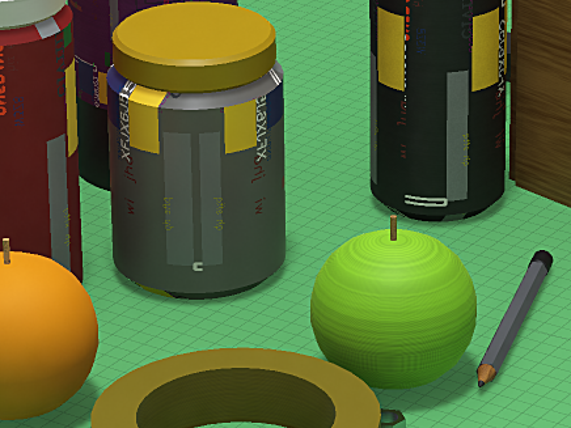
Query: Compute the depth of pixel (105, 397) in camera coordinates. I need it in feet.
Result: Its depth is about 4 ft.
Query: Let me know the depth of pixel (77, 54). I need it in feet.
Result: The depth is 5 ft.
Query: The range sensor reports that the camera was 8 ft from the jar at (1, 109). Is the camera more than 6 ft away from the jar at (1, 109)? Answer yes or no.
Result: yes
